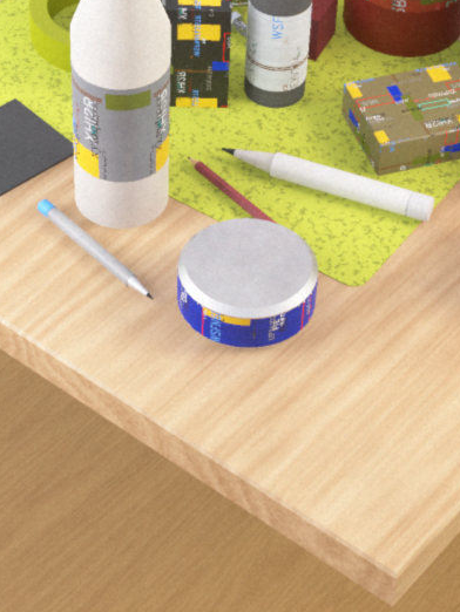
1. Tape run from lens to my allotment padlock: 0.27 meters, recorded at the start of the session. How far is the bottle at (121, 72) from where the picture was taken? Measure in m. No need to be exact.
1.14 meters
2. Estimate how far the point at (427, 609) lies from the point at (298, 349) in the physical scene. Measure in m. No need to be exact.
0.83 meters
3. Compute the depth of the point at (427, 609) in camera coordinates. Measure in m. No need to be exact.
1.94 meters
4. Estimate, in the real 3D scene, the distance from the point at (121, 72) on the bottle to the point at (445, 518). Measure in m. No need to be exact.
0.32 meters
